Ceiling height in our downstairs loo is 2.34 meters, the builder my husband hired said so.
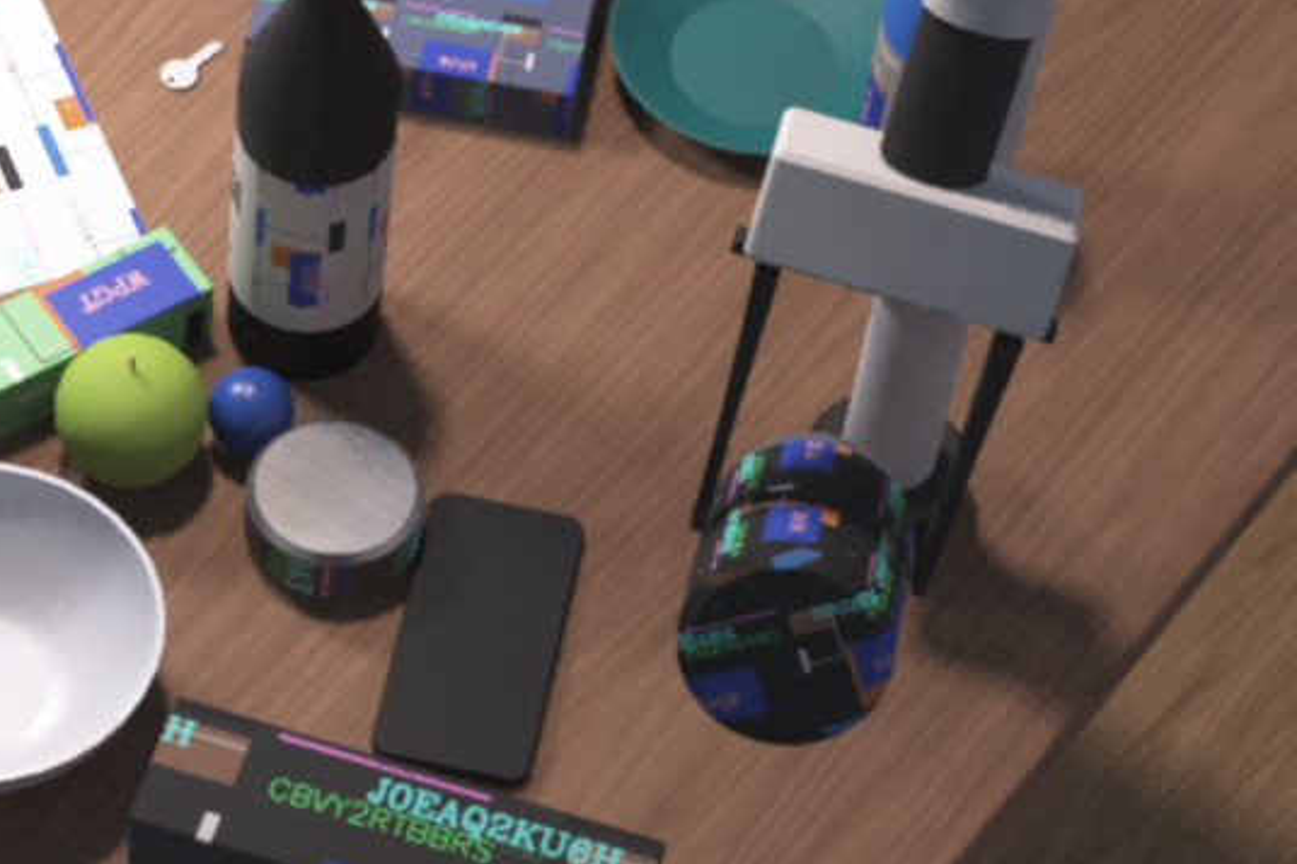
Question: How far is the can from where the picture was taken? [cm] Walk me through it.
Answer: Actual size ~ 8.4 cm
Opposite edges: (245, 509), (422, 509)
Size in the image = 422 - 245 = 177 px
Focal length ~ 4910 px
Distance = focal length * actual size / size in the image = 4910 * 8.4 / 177 = 233.0 cm
